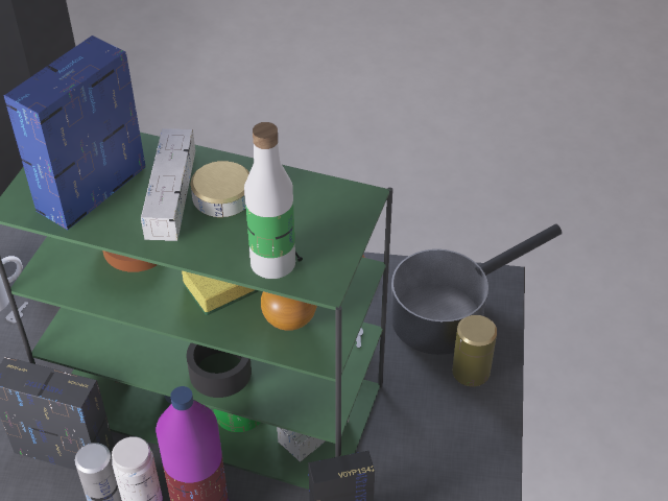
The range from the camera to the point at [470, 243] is 3.3 metres.
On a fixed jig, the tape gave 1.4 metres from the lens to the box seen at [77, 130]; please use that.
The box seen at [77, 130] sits 1.4 metres from the camera.
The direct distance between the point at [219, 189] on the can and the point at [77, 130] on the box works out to 0.2 metres.
